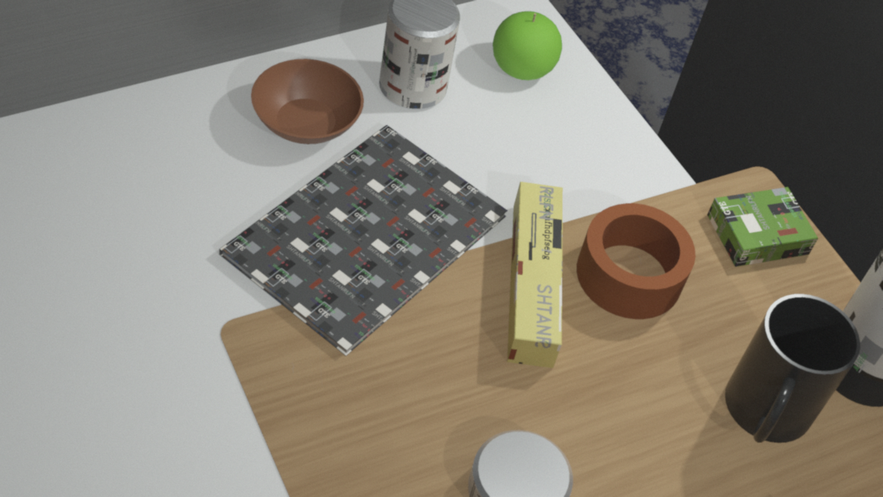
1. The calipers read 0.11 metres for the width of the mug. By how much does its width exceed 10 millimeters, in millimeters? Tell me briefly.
That would be 100 millimeters.
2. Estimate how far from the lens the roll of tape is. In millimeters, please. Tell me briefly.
1720 millimeters from the camera.
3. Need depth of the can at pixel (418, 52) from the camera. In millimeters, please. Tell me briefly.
1761 millimeters from the camera.
